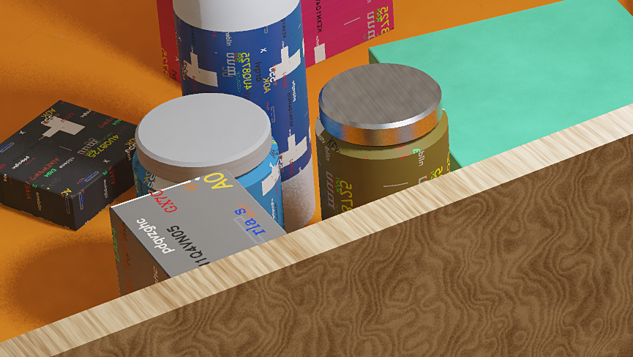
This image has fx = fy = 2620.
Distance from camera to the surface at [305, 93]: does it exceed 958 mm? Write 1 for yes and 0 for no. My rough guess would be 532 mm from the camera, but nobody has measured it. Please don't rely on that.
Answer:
1
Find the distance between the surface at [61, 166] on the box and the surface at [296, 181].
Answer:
approx. 157 mm
